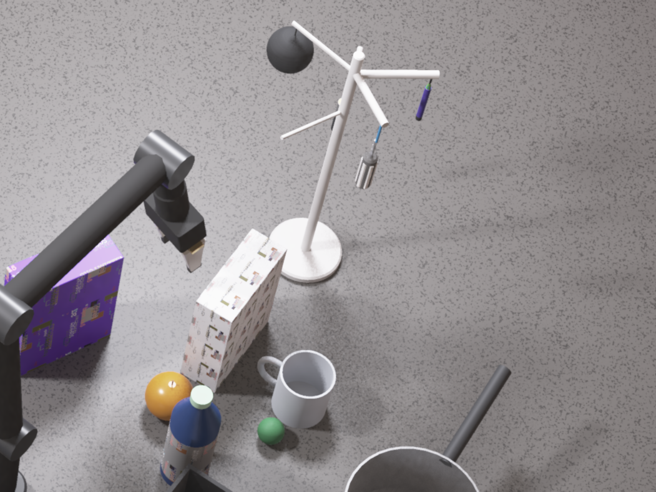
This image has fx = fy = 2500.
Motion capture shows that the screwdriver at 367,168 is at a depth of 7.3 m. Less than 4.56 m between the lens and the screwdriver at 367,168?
no
